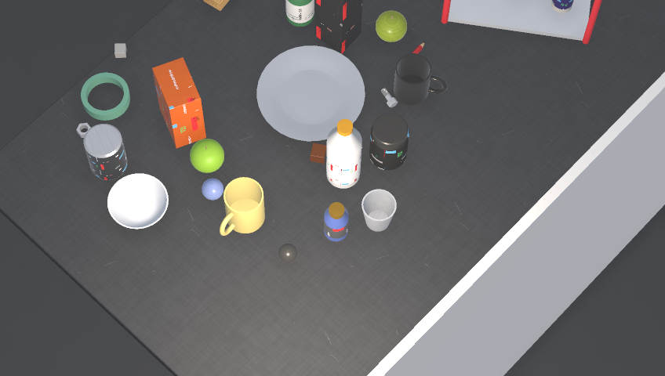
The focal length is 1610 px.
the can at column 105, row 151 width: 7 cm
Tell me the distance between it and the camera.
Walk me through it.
Real span ≈ 7.0 cm (your figure)
Opposite edges: (87, 156), (124, 147)
Apparent span = sqrt((124 - 87)^2 + (156 - 147)^2) = 38 px
Depth = focal length * real span / apparent span = 1610 * 7.0 / 38 = 296.6 cm
